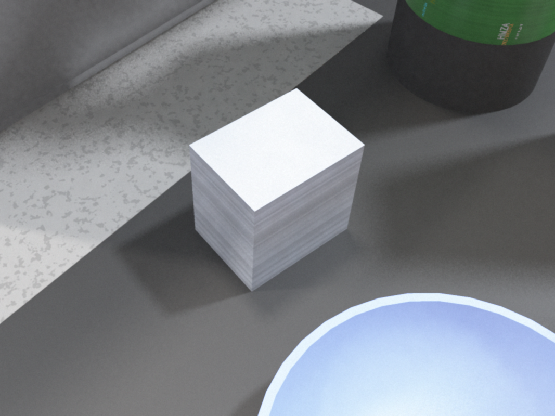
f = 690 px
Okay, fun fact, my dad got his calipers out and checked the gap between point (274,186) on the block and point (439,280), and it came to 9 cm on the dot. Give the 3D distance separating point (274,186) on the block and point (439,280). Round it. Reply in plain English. As the crow flies, point (274,186) on the block to point (439,280) is 9 cm.
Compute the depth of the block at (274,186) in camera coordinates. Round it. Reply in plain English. The depth of the block at (274,186) is 25 cm.
